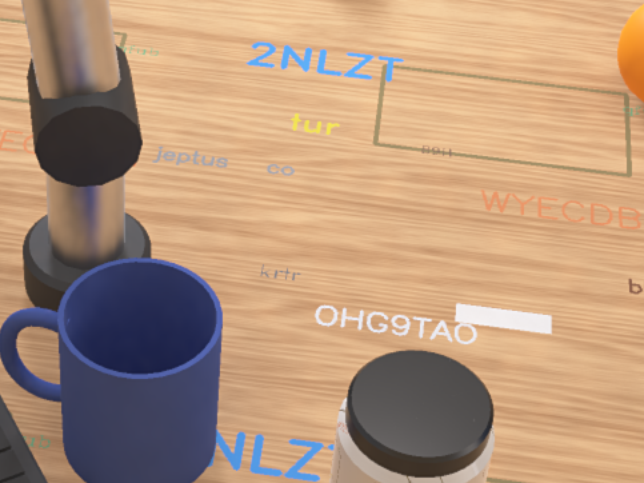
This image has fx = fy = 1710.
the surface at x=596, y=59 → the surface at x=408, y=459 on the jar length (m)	0.51
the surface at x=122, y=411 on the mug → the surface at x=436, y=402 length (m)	0.16
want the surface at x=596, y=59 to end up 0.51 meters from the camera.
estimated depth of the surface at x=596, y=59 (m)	1.22
